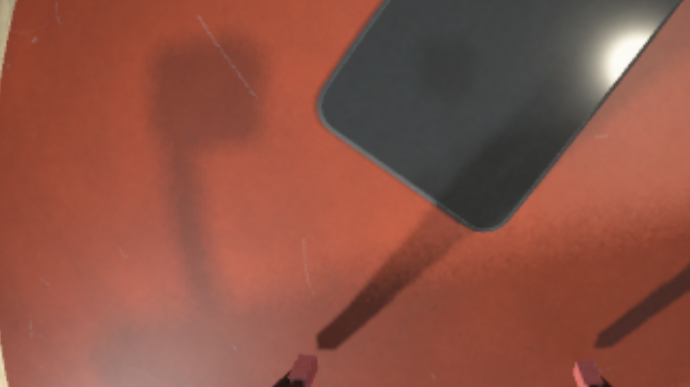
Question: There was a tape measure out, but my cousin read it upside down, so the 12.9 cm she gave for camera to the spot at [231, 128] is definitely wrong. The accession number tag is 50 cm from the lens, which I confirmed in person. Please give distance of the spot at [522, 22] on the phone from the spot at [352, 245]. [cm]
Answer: 9.7 cm

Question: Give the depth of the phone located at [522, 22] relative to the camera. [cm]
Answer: 13.3 cm

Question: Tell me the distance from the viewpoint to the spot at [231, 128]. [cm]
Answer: 17 cm

